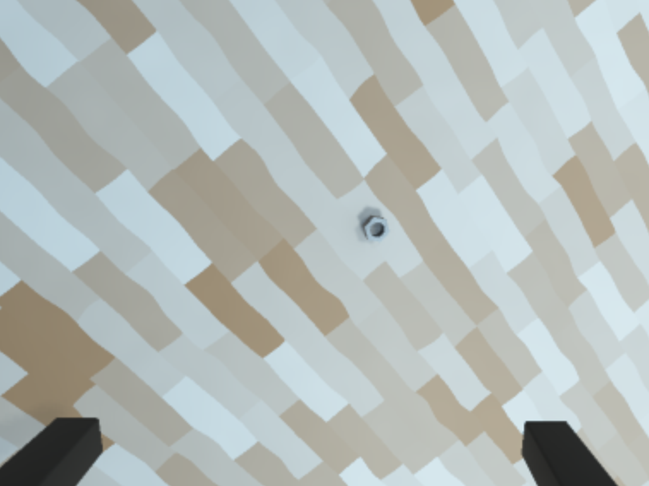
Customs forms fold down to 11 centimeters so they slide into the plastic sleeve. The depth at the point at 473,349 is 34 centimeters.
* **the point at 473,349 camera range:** 34 centimeters
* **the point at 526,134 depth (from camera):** 31.3 centimeters
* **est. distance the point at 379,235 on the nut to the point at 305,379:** 9.6 centimeters
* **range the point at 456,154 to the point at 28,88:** 21.2 centimeters
